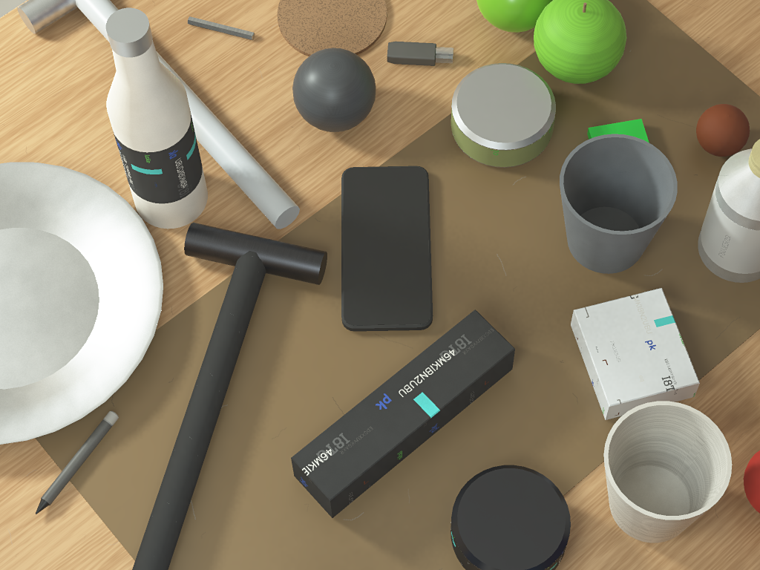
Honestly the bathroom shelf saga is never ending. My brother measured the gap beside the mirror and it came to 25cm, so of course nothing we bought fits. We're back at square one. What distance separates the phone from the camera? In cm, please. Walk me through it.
Physical size: about 7.1 cm
Edges: (341, 249), (430, 249)
Size in the image = 430 - 341 = 89 px
Focal length: about 1610 px
Depth = focal length * physical size / size in the image = 1610 * 7.1 / 89 = 128.4 cm
